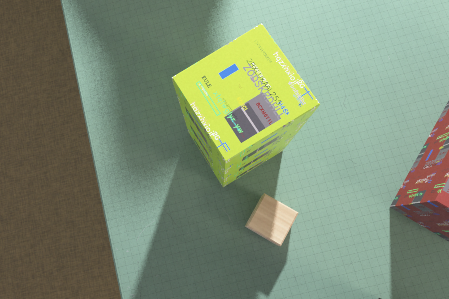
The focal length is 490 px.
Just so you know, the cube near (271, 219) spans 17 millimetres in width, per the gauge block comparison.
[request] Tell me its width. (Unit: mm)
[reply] 17
